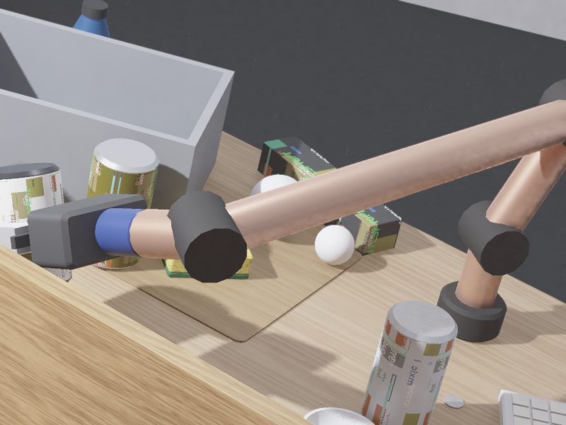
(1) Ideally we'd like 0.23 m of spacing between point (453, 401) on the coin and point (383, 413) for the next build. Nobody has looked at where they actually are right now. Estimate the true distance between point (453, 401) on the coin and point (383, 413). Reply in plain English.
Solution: Around 0.12 m, point to point.
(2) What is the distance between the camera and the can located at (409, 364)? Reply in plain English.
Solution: Around 1.53 m.
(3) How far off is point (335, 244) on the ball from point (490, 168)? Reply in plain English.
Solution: I get 2.23 m.
